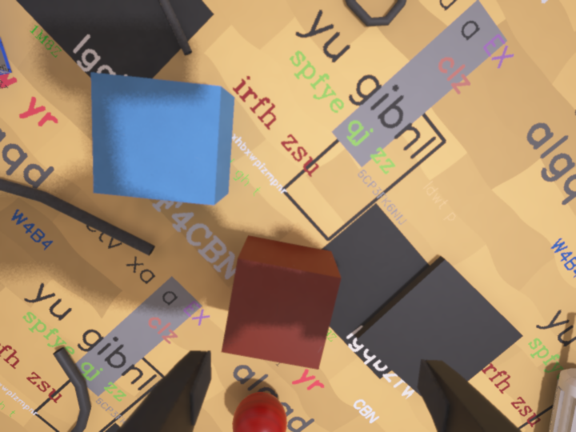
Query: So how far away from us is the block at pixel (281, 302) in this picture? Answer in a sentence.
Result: Measured from the camera, the block at pixel (281, 302) is 16.7 centimeters away.
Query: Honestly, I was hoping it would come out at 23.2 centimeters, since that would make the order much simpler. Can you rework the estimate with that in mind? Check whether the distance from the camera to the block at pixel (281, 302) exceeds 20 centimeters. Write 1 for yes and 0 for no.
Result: 0
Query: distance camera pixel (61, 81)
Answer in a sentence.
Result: Relative to the camera, pixel (61, 81) sits at a depth of 18.5 centimeters.
